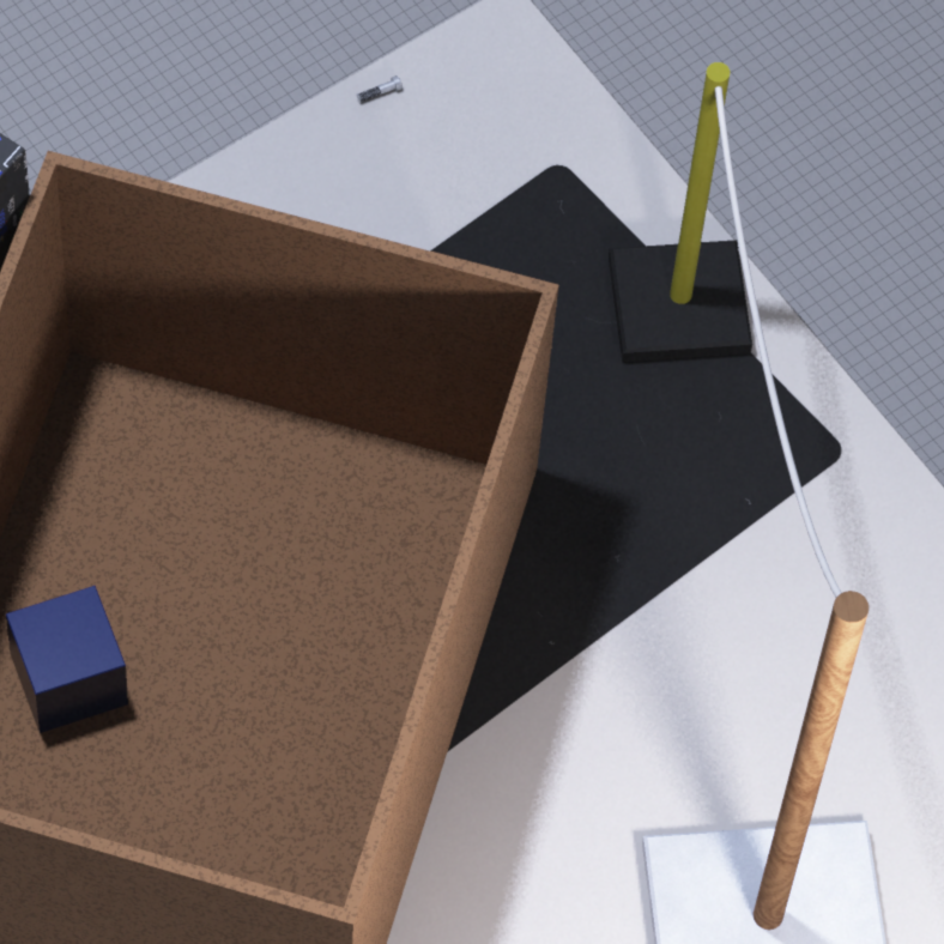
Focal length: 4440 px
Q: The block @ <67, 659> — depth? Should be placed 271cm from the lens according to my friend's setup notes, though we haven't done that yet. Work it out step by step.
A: Physical size ≈ 5.9 cm
Endpoints: (18, 675), (116, 642)
Size in pixels = √((116 - 18)² + (675 - 642)²) = 103 px
Distance = focal length × physical size / size in pixels = 4440 × 5.9 / 103 = 254.3 cm
